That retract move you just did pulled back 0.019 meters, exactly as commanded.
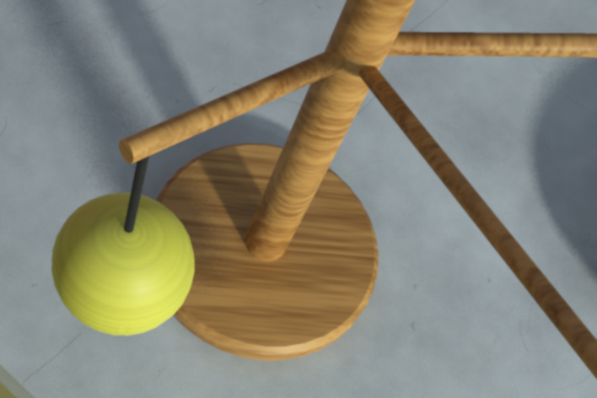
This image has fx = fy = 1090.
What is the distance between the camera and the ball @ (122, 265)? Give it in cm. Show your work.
True size: about 5.5 cm
Edge pixels: (72, 213), (173, 314)
Size in the image = sqrt((173 - 72)^2 + (314 - 213)^2) = 143 px
Depth = focal length * true size / size in the image = 1090 * 5.5 / 143 = 41.9 cm
